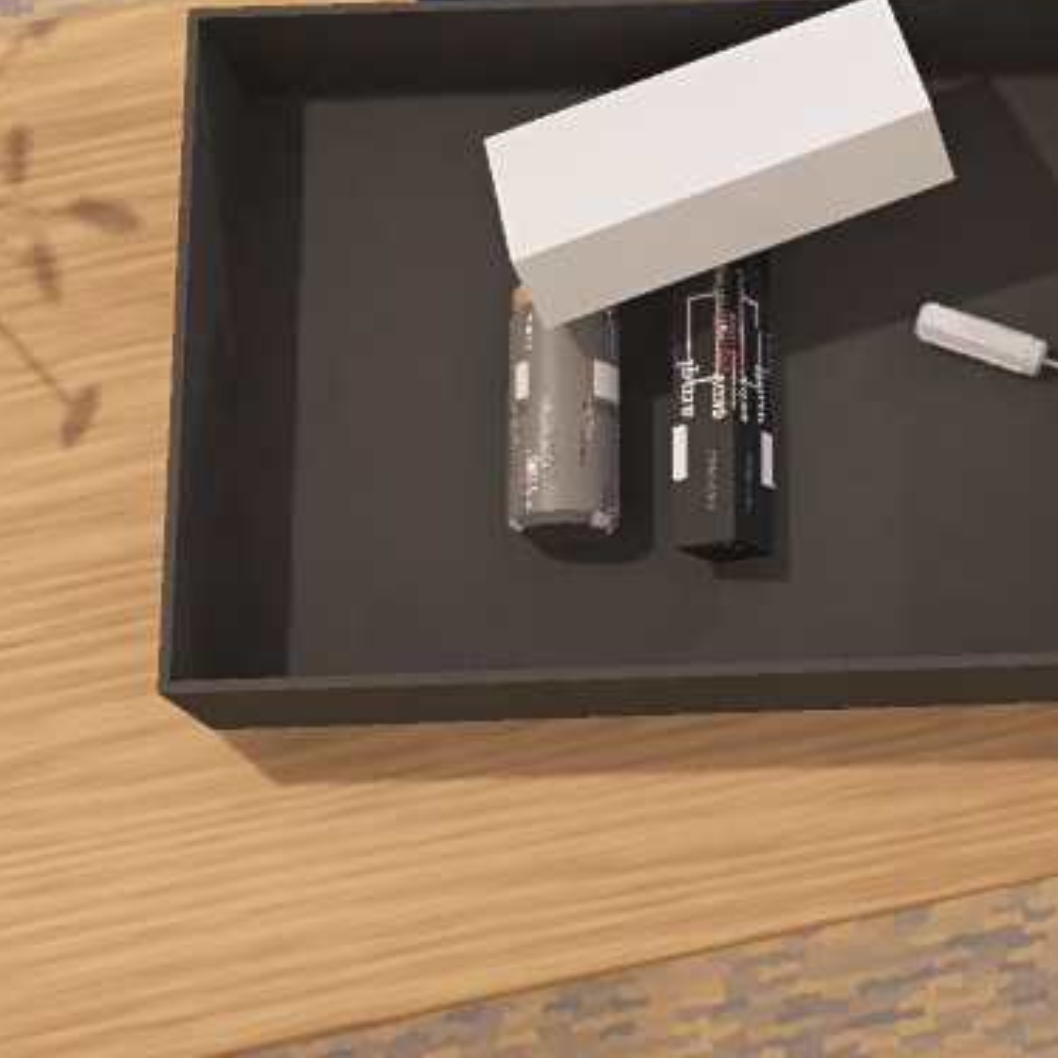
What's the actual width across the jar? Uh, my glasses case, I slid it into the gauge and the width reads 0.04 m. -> Around 0.06 m, I'd say.
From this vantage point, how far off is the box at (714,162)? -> It's about 1.55 m away.
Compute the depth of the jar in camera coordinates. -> Estimated at 1.6 m.
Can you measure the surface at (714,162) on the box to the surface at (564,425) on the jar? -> Around 0.18 m.
